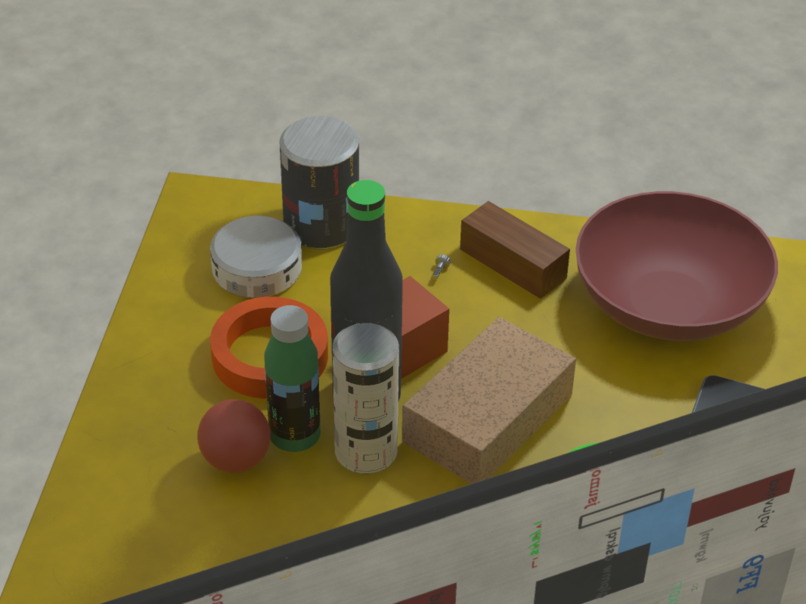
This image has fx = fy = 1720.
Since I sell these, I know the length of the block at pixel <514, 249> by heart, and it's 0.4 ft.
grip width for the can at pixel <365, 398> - 0.2 ft.
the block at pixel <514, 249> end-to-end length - 0.4 ft.
